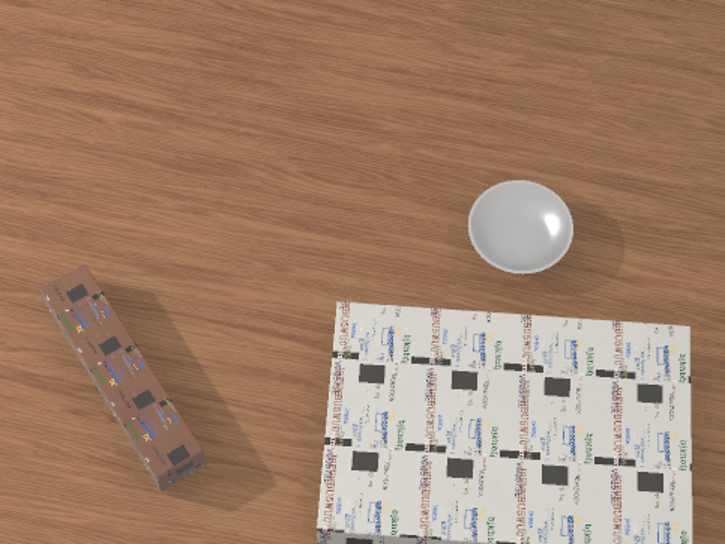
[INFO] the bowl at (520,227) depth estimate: 1.49 metres
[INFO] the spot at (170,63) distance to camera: 1.57 metres
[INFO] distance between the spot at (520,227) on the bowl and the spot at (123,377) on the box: 0.38 metres
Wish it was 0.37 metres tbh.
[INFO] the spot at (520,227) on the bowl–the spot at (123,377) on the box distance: 0.38 metres
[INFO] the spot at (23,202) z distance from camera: 1.5 metres
